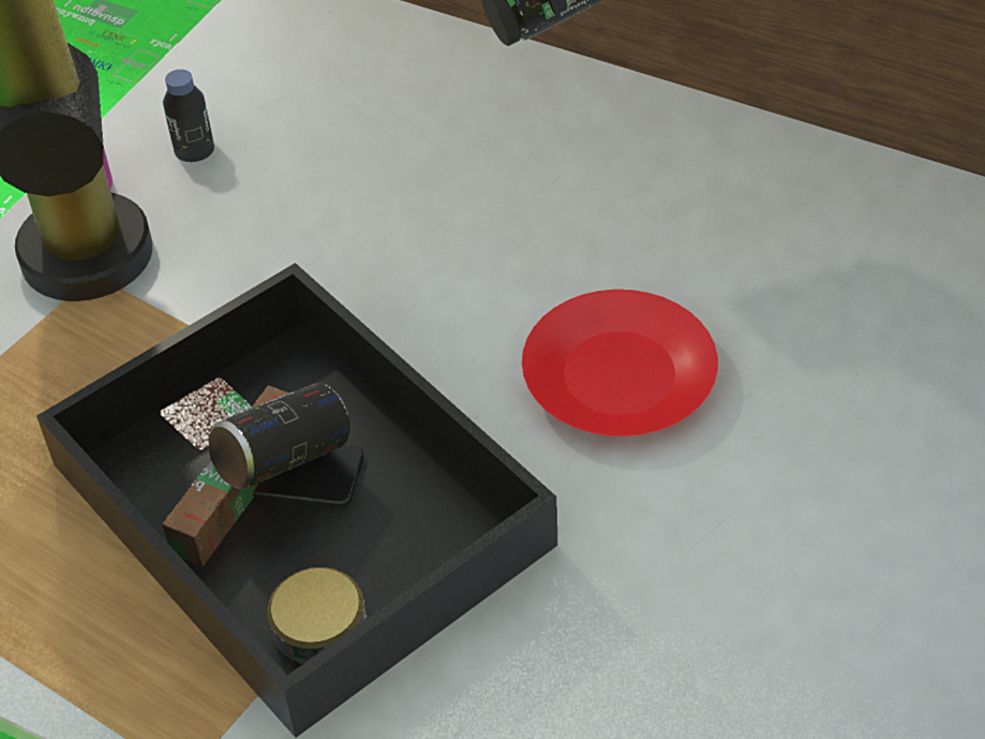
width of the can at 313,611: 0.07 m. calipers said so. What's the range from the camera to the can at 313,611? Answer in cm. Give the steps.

Actual size ≈ 7.0 cm (as stated)
Opposite edges: (272, 637), (352, 579)
Apparent size = √((352 − 272)² + (637 − 579)²) = 99 px
Focal length ≈ 1780 px
Depth = focal length × actual size / apparent size = 1780 × 7.0 / 99 = 125.9 cm
